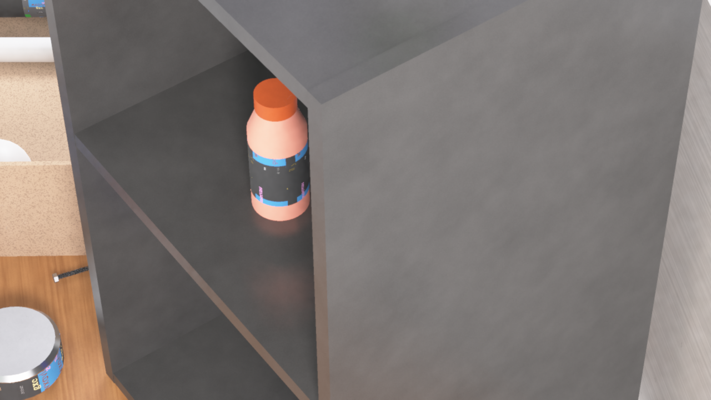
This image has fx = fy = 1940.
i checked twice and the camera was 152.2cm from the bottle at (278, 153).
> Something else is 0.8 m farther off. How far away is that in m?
2.322 m.
